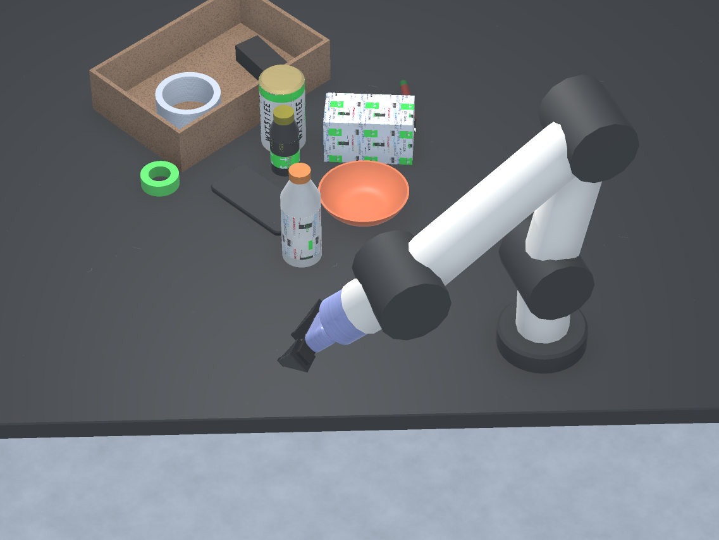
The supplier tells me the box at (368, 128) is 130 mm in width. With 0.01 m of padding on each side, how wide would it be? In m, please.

0.15 m

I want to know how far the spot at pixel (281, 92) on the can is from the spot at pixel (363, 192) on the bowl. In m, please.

0.19 m

